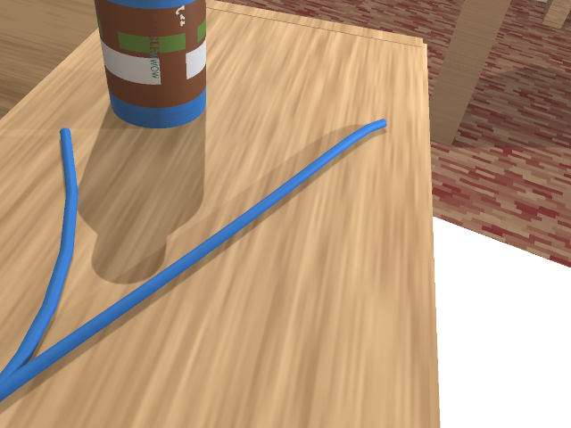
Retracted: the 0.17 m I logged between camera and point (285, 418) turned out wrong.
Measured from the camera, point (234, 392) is 0.2 m away.
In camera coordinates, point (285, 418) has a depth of 0.19 m.
